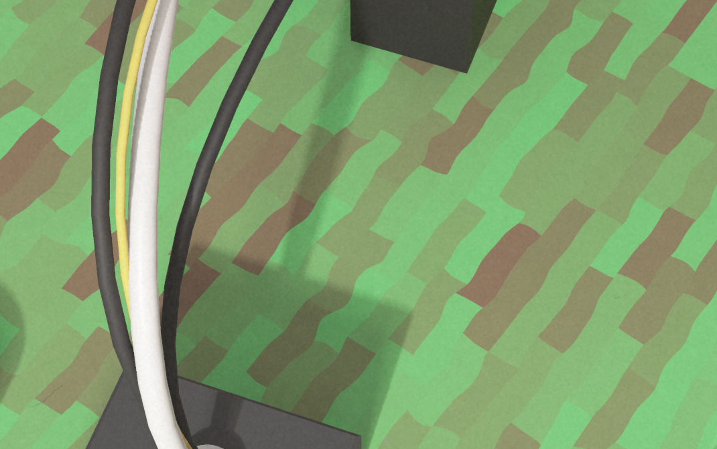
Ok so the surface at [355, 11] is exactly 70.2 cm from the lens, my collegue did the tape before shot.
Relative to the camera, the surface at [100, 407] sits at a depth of 63.6 cm.
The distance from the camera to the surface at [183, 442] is 54.4 cm.
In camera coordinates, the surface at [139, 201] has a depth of 49.8 cm.
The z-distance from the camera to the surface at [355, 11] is 70.2 cm.
